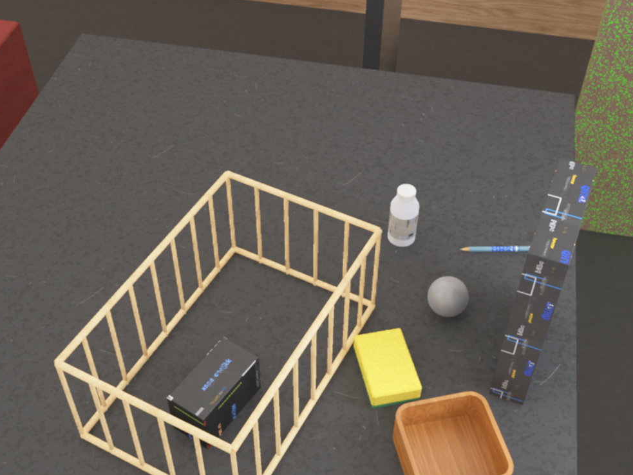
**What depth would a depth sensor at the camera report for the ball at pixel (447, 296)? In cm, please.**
132cm

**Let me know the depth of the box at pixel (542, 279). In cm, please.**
106cm

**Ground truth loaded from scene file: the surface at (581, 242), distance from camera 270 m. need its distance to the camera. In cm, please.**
That 270 m doesn't fit this picture. I'd estimate 272cm.

